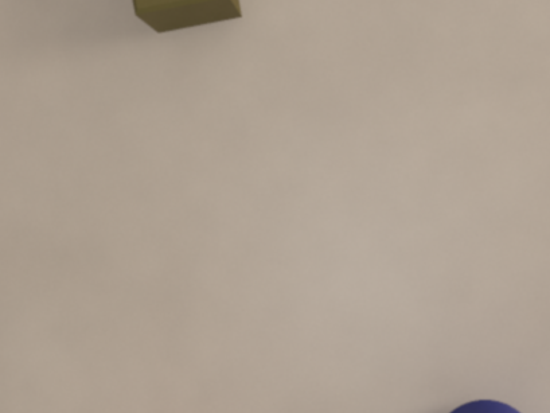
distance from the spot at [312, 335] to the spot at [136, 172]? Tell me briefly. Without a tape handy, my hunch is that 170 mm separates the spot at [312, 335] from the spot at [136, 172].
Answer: approx 81 mm
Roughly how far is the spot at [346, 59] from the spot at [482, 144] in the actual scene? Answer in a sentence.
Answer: I'd say 52 mm.
